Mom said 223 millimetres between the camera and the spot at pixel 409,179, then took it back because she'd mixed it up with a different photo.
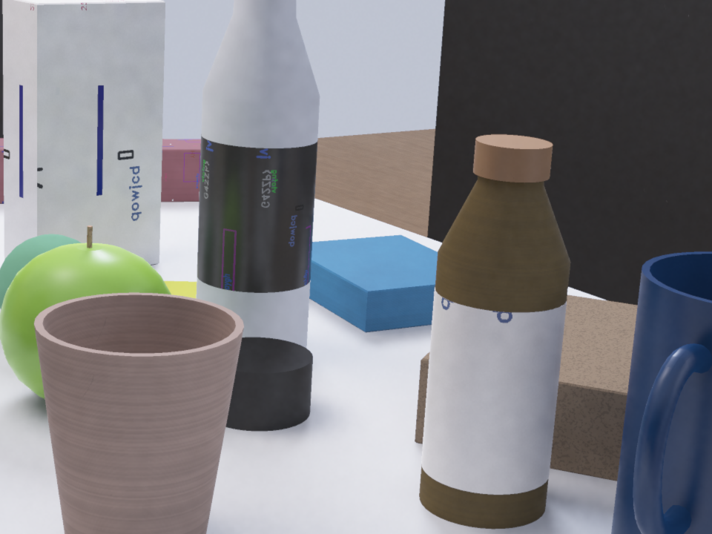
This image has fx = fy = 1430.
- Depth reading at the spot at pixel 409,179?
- 5905 millimetres
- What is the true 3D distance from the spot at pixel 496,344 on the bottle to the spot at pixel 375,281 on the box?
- 275 millimetres
